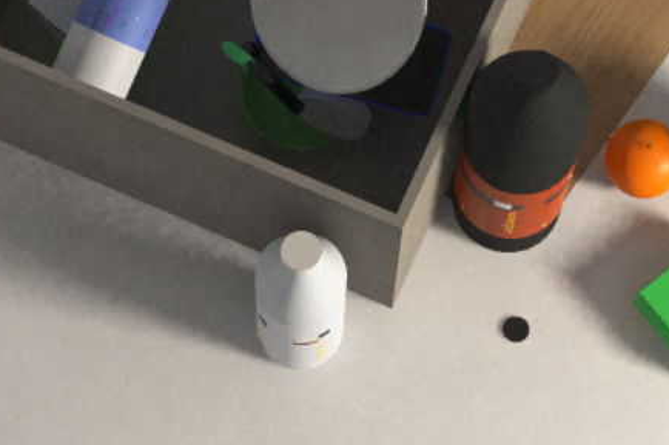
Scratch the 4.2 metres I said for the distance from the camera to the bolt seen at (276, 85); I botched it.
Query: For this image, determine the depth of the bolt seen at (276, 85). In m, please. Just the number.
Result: 2.29
